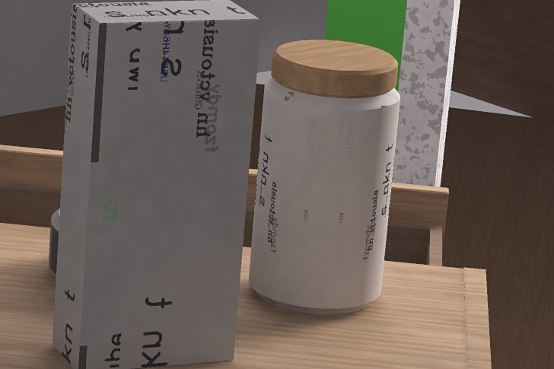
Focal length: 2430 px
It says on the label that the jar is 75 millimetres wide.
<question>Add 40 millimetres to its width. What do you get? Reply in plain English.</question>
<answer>That would be 115 millimetres.</answer>
